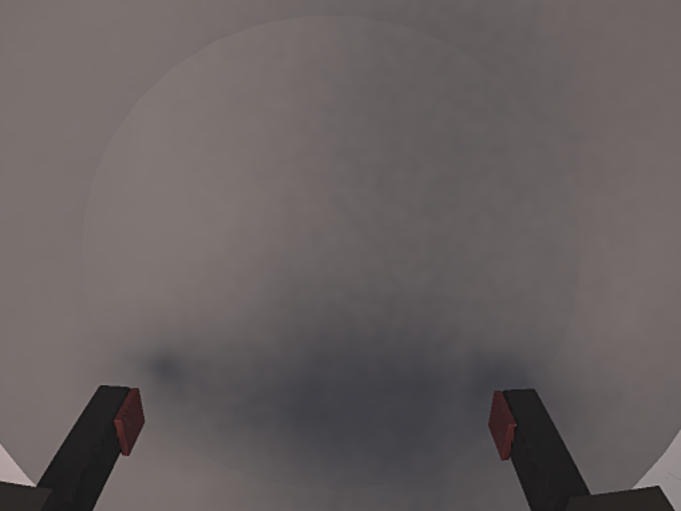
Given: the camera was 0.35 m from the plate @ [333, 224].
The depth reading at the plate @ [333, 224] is 0.35 m.
